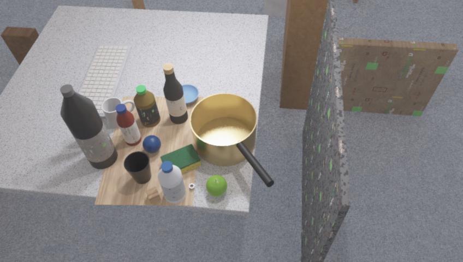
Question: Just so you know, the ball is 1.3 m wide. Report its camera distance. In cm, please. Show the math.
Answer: 1.3 m can't be right, so I'll go by the picture.
Physical span ≈ 5.4 cm
Opposite edges: (142, 144), (160, 144)
Span in the image = 160 − 142 = 18 px
Focal length ≈ 380 px
Distance from the camera = focal length × physical span / span in the image = 380 × 5.4 / 18 = 114.0 cm
